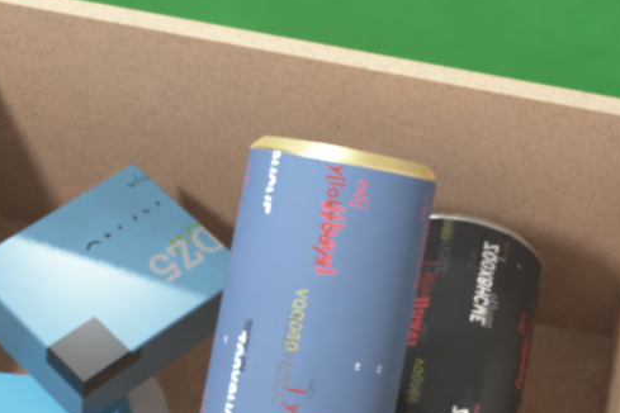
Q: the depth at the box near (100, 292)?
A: around 69.2 centimetres
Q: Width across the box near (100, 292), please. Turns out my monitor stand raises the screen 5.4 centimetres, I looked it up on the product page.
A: around 9 centimetres
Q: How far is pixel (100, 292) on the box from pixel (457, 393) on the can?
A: around 14.3 centimetres
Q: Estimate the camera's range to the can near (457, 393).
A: around 65.8 centimetres
